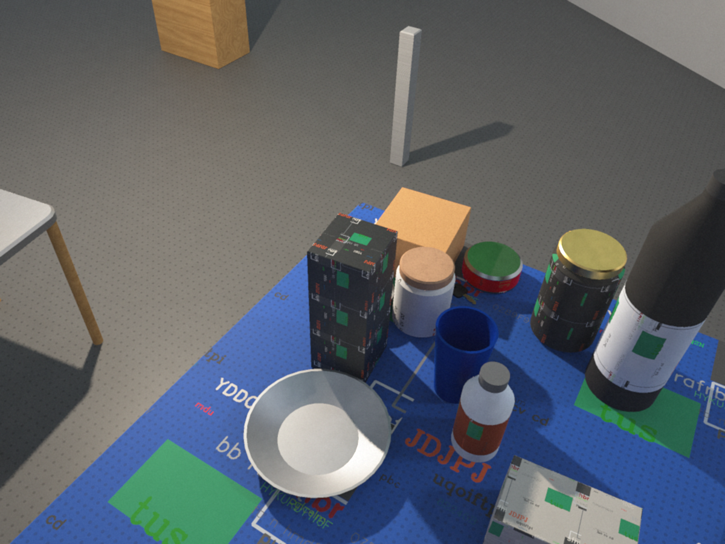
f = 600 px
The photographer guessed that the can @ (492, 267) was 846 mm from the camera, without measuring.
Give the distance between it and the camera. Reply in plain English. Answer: Roughly 865 mm from the viewpoint.
